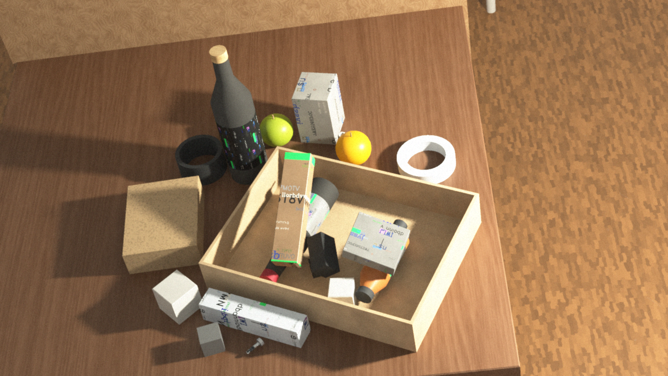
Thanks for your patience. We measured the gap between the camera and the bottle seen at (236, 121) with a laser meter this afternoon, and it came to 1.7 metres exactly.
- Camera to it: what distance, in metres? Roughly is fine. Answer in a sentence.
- The camera is 1.7 metres from the bottle seen at (236, 121).
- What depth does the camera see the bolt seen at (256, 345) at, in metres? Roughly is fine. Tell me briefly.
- 1.6 metres.
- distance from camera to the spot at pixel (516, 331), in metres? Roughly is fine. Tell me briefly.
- 2.3 metres from the camera.
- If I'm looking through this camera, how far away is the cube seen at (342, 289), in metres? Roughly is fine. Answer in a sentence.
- The camera is 1.6 metres from the cube seen at (342, 289).
